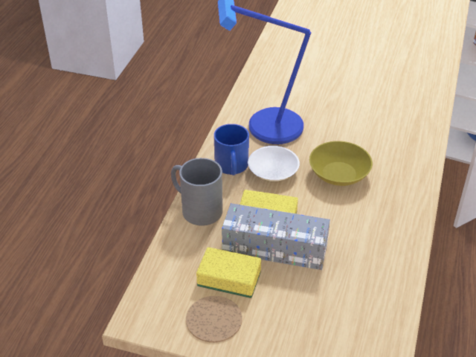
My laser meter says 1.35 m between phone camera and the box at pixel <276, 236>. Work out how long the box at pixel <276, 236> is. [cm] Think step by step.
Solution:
Depth ~ 135.0 cm (as stated)
Edge pixels: (222, 227), (327, 244)
Span in pixels = sqrt((327 - 222)**2 + (244 - 227)**2) = 106 px
Focal length ~ 760 px
True span = depth * span in pixels / focal length = 135.0 * 106 / 760 = 18.8 cm
